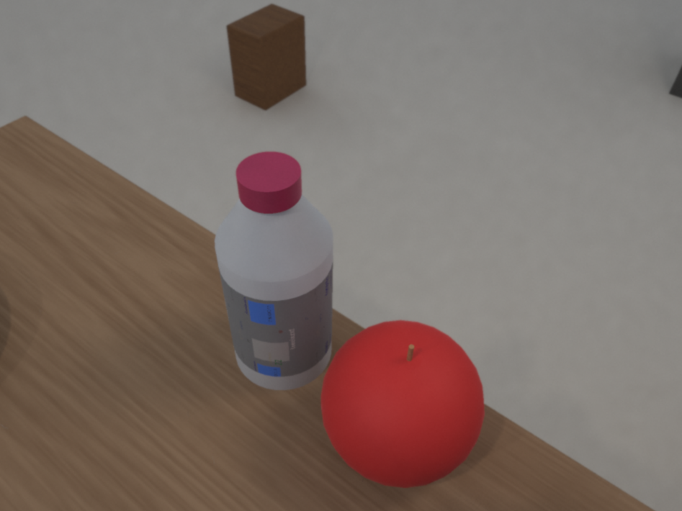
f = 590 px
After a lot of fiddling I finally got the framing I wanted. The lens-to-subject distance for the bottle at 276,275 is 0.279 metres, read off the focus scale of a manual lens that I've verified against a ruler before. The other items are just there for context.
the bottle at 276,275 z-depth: 0.279 metres
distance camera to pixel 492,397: 1.256 metres
